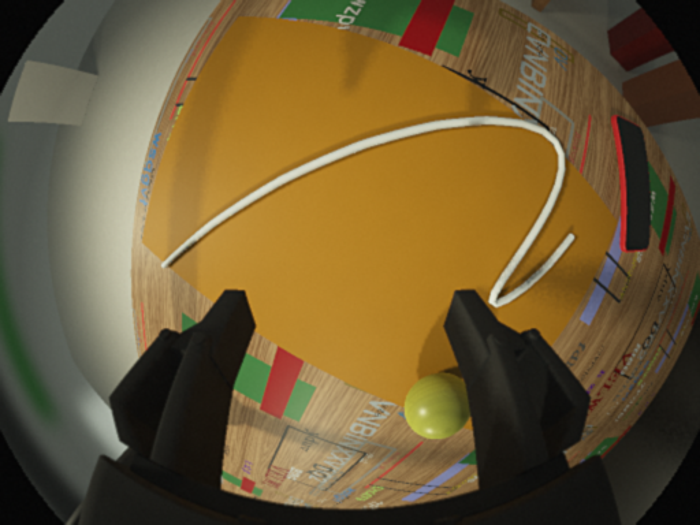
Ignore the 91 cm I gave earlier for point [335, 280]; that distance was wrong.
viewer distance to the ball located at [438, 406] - 14 cm
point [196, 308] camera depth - 20.9 cm
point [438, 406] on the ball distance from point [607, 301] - 21.8 cm
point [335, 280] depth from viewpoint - 18 cm
